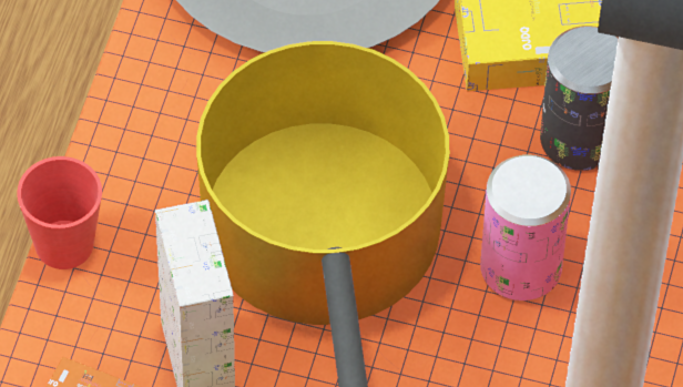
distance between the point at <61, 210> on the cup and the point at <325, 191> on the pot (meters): 0.22
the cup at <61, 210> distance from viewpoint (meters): 3.12
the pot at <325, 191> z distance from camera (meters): 3.15
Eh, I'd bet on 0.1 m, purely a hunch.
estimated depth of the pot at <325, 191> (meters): 3.15
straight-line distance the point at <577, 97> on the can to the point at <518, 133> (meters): 0.12
